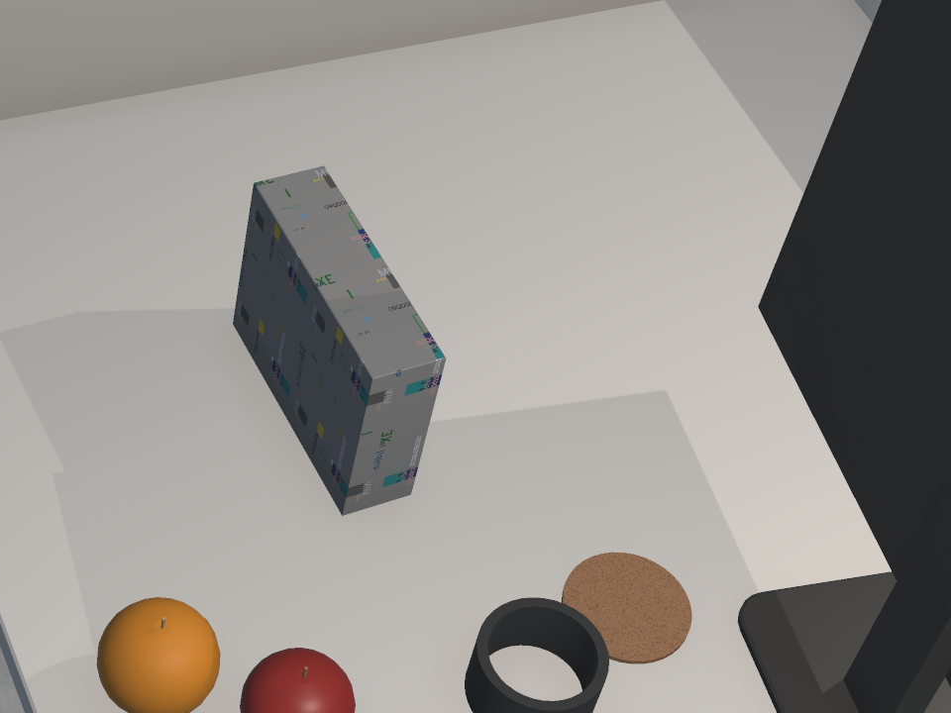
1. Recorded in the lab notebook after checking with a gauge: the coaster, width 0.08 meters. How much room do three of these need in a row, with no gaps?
Going by the figure you gave, it's 0.24 meters.
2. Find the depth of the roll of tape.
The camera is 1.37 meters from the roll of tape.
